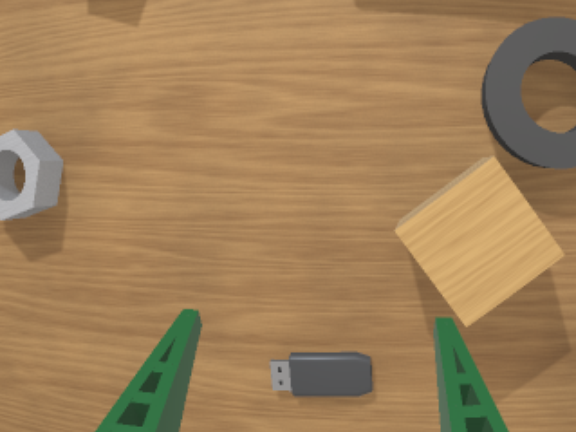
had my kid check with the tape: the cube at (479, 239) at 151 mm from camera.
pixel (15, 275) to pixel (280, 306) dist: 111 mm
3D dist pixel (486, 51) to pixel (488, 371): 104 mm
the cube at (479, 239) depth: 151 mm
